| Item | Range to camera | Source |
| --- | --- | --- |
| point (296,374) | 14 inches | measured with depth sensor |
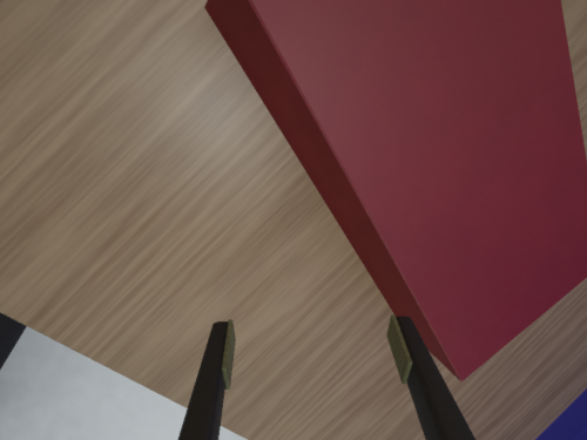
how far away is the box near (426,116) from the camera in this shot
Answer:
About 7.9 inches
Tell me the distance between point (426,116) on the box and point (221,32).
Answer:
About 5.7 inches
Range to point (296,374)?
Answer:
14 inches
